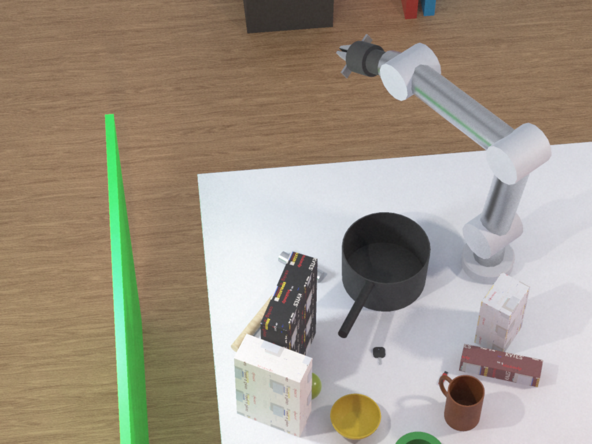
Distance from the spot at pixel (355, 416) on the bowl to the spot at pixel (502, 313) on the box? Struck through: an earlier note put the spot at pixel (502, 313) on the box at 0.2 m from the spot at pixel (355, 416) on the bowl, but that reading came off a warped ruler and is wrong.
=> 0.39 m.
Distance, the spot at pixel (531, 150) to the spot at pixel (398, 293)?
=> 0.48 m.
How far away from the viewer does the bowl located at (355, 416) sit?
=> 3.46 m.
